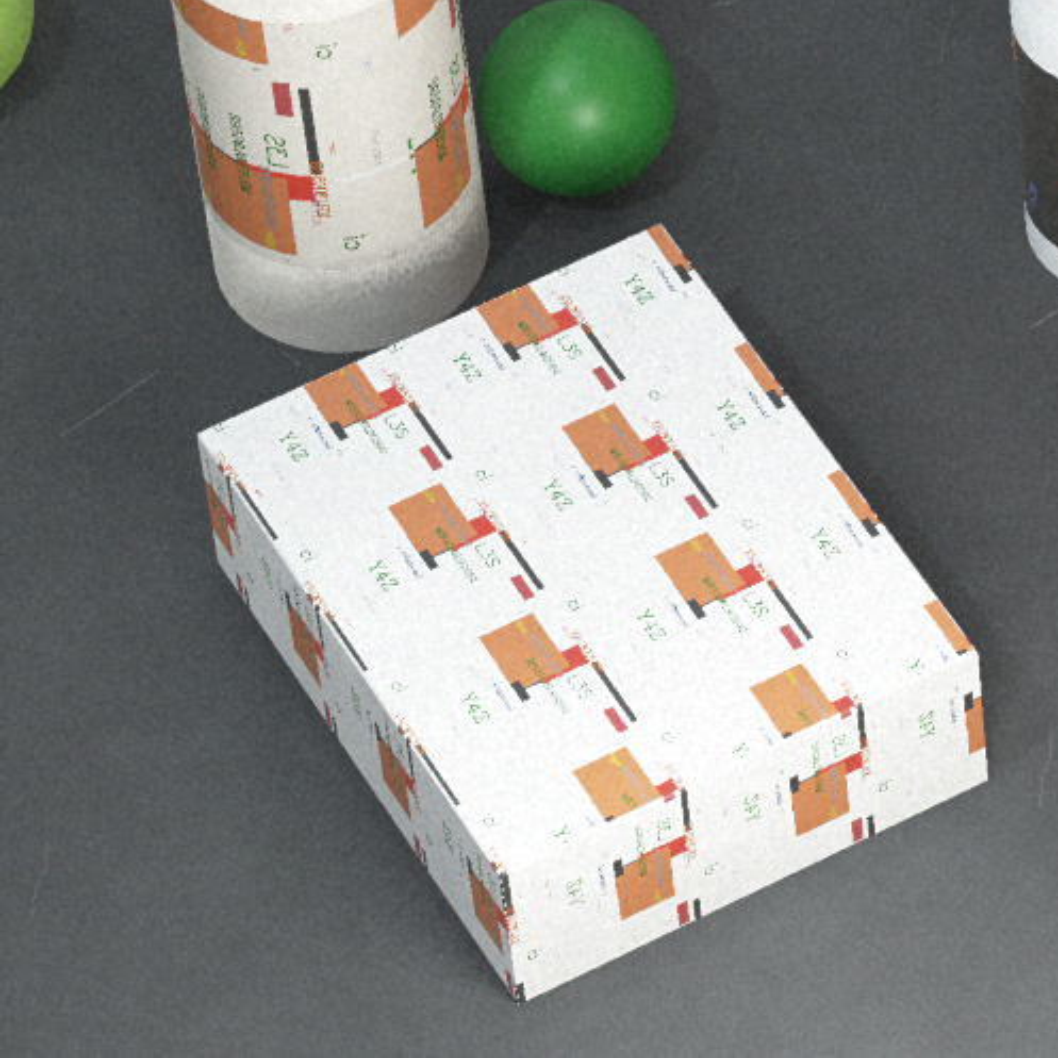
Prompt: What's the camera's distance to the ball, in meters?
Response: Roughly 3.28 m.

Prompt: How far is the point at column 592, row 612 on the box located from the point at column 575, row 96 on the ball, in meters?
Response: Roughly 0.22 m.

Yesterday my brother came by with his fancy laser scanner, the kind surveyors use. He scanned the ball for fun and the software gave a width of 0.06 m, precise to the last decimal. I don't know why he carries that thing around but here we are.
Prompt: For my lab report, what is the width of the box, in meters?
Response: Roughly 0.16 m.

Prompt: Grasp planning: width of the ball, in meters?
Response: 0.06 m.

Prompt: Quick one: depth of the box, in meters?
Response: Roughly 2.99 m.

